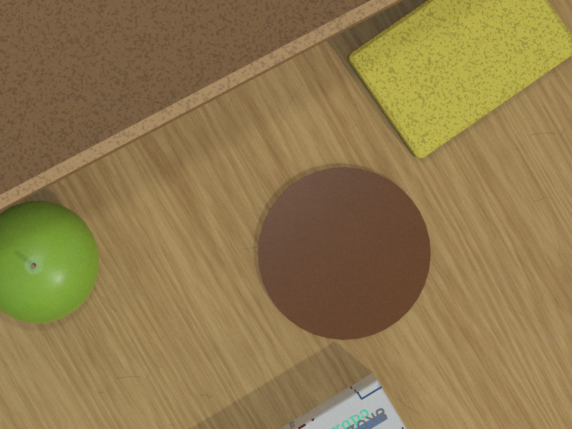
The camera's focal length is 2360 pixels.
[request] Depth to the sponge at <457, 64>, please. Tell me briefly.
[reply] 1.22 m, roughly.
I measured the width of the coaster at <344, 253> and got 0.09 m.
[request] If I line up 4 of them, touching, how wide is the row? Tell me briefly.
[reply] It works out to 0.36 m.
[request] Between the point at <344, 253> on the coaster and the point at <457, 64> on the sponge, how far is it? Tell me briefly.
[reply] Straight line: 0.12 m.
